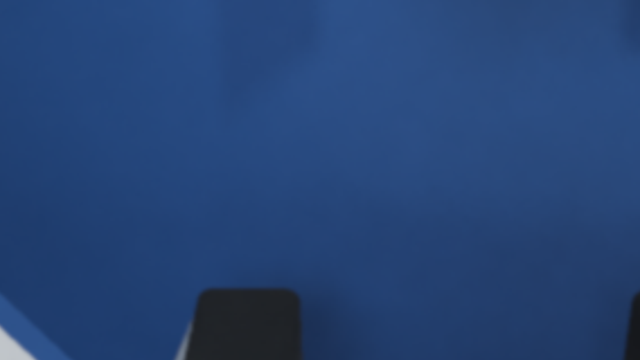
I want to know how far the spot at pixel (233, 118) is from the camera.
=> ~0.128 meters
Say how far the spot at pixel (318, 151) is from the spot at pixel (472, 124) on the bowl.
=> ~0.018 meters
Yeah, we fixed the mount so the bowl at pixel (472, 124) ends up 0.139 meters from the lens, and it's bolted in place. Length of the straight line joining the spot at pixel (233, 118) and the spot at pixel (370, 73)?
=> ~0.018 meters
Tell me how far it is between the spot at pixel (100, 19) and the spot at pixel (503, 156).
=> ~0.052 meters
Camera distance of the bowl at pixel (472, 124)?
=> 0.139 meters
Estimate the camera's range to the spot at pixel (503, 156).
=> ~0.141 meters
